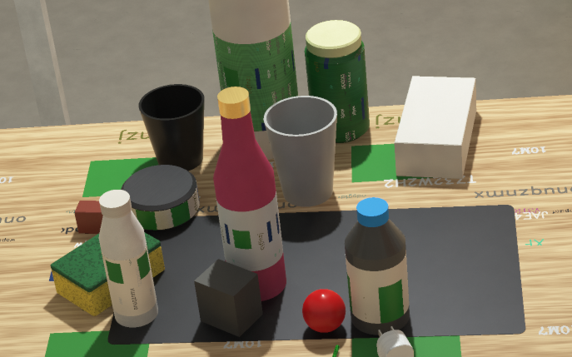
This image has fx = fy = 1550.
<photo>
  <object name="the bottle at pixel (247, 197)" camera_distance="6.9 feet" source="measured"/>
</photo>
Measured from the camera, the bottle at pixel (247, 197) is 6.9 feet away.
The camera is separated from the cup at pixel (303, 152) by 7.6 feet.
